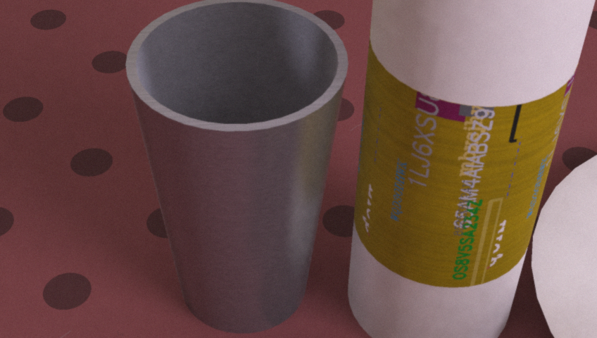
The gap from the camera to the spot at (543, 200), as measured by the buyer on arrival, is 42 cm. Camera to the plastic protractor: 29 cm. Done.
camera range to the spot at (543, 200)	42 cm
